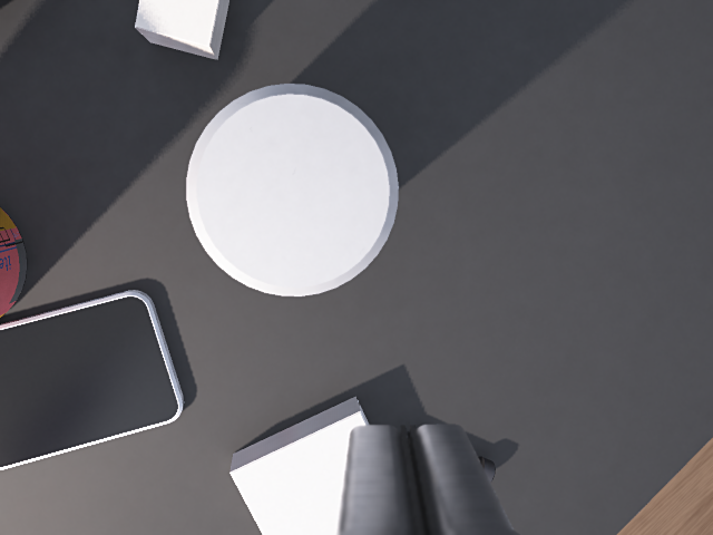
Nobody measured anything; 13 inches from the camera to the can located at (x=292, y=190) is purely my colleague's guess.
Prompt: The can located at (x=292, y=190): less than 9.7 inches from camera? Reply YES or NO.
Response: YES

